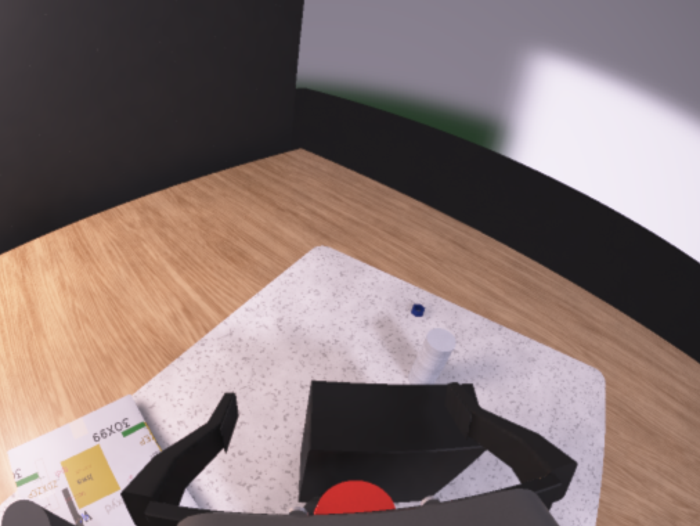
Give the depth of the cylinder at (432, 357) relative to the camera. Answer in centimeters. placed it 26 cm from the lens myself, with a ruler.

26 cm.

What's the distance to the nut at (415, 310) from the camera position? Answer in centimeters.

35 cm.

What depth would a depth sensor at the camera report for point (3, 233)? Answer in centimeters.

33 cm.

